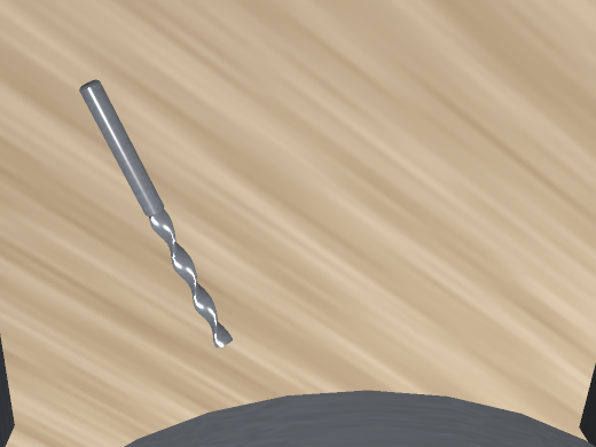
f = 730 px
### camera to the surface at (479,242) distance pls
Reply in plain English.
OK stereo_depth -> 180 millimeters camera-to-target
It's 180 millimeters away.

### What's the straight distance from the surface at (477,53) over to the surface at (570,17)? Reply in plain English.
It comes to 20 millimeters.

